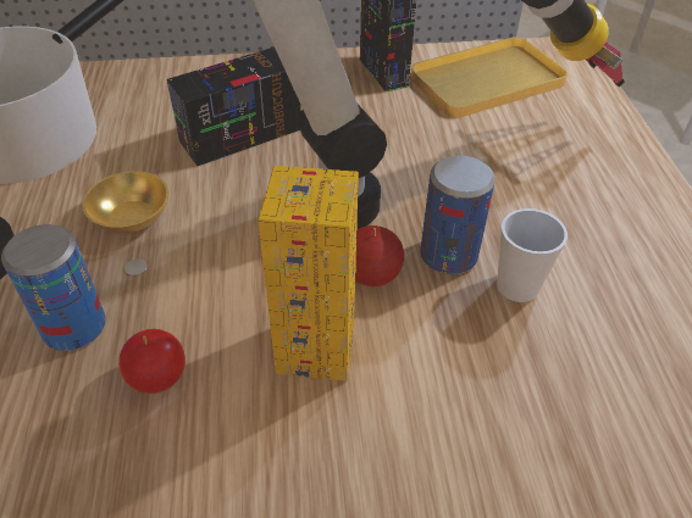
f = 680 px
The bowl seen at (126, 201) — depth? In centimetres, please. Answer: 83.3 centimeters
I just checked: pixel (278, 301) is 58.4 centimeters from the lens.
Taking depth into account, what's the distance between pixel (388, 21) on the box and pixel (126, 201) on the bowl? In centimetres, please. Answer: 43.2 centimeters
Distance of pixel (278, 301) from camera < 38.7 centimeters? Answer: nope
